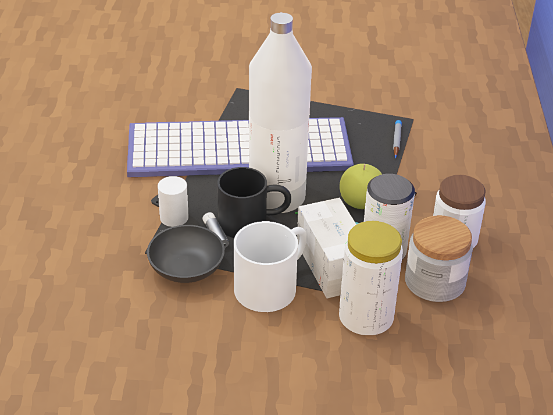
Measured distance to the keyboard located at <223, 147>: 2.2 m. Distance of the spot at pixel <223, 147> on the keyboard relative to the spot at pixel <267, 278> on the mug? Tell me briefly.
0.47 m

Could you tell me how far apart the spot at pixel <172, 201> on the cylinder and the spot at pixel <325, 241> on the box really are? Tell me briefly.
It comes to 0.32 m.

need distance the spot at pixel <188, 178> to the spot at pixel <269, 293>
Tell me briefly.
It comes to 0.42 m.

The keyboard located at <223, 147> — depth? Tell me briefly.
The answer is 2.2 m.

